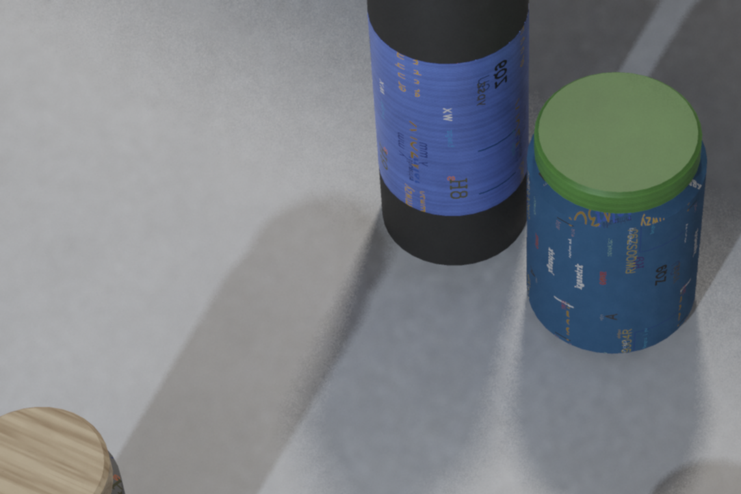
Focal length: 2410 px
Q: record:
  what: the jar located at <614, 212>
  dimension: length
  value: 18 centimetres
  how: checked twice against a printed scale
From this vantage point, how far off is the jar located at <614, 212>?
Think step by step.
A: Physical size ≈ 18.0 cm, as given
Endpoints: (616, 72), (616, 353)
Size in the image = 353 - 72 = 281 px
Distance = focal length · physical size / size in the image = 2410 · 18.0 / 281 = 154.4 cm
